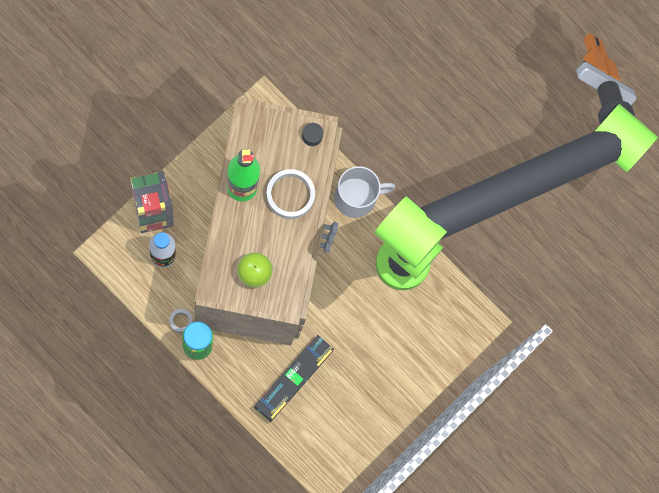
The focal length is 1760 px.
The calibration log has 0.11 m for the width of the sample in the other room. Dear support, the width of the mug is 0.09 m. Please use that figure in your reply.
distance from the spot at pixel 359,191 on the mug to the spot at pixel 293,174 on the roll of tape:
0.29 m
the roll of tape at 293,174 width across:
0.08 m
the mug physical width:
0.09 m
